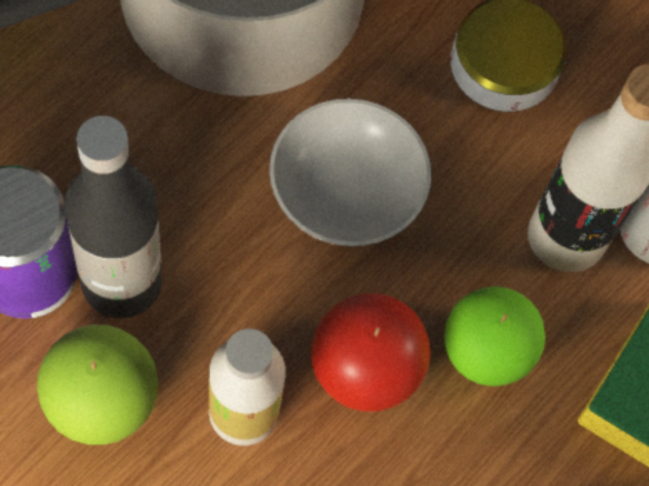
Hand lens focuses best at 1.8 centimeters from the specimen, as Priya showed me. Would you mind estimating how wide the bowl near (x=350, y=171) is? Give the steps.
Distance from the camera ≈ 113.6 cm
Endpoints: (269, 172), (430, 172)
Span in pixels = 430 − 269 = 161 px
Focal length ≈ 1540 px
Physical span = distance from the camera × span in pixels ÷ focal length = 113.6 × 161 ÷ 1540 = 11.9 cm
